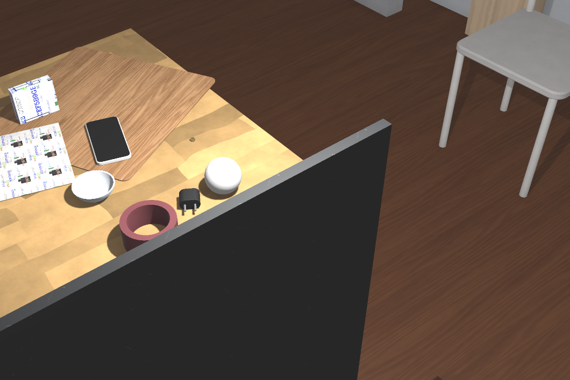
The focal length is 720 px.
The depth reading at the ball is 1.31 m.
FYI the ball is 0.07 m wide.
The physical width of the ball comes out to 0.07 m.
